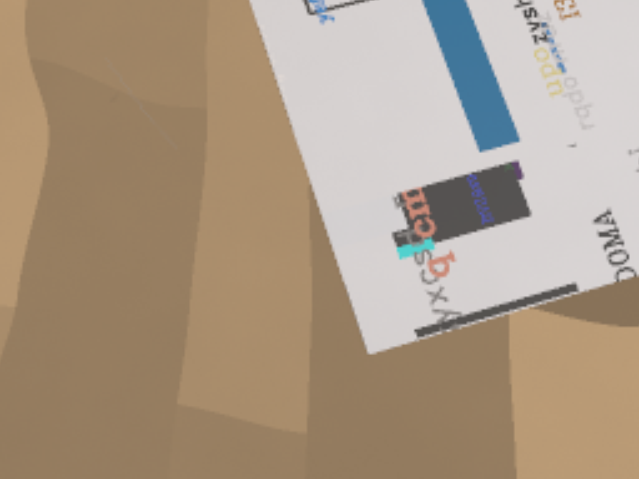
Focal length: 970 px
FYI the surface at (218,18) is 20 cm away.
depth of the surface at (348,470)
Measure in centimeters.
18

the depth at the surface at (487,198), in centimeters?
19.8

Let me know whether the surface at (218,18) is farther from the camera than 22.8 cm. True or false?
false

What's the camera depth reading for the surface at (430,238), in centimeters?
19.4

